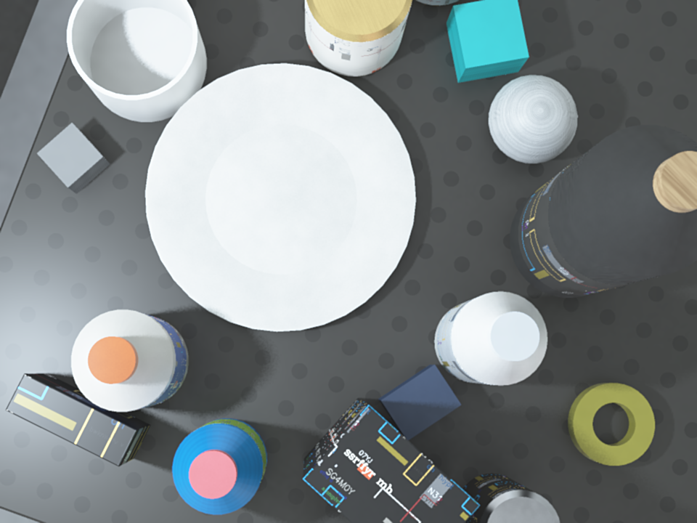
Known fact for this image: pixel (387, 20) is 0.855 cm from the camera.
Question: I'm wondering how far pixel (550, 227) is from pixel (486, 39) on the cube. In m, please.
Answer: 0.189m.

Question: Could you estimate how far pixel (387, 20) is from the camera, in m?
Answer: It looks closer to 0.855m, so I'd double-check that 0.855 cm.

